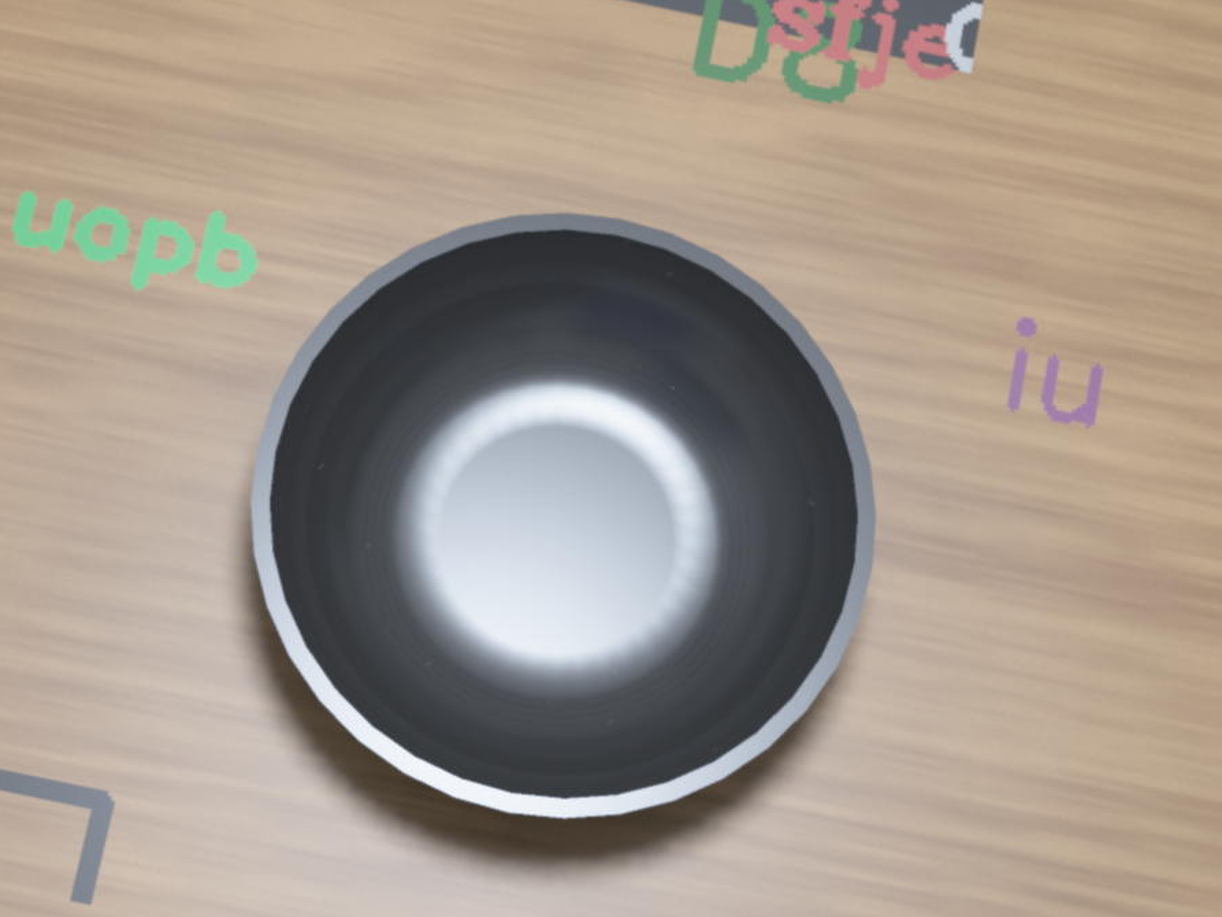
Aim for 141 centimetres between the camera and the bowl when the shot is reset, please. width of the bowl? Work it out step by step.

Depth ≈ 61.7 cm
Edge pixels: (263, 429), (863, 600)
Apparent size = √((863 − 263)² + (600 − 429)²) = 624 px
Focal length ≈ 3730 px
Actual size = depth × apparent size / focal length = 61.7 × 624 / 3730 = 10.3 cm
